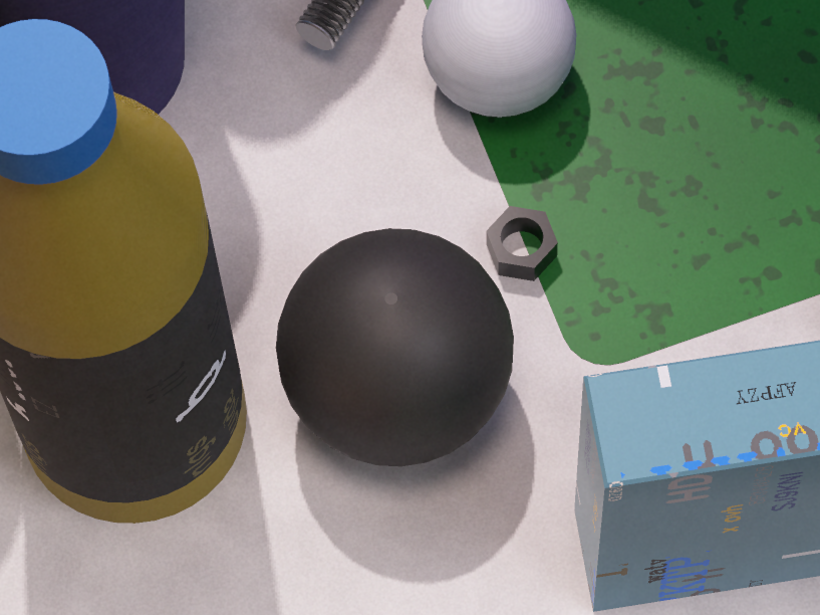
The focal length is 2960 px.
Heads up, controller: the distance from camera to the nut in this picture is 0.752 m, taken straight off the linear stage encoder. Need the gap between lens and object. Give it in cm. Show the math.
Distance from the camera ≈ 75.2 cm (your figure)
There's nothing to calculate: the depth is 75.2 cm.
